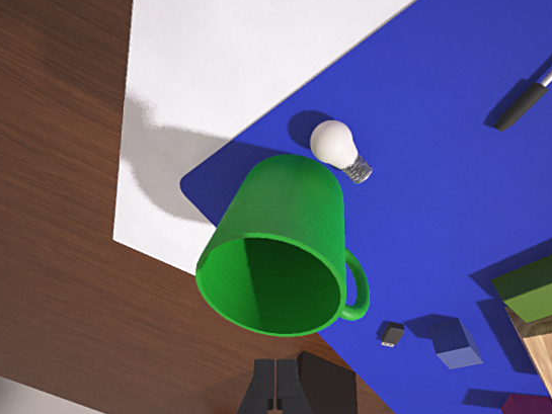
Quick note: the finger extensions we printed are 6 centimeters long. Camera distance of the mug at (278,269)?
~23.4 centimeters.
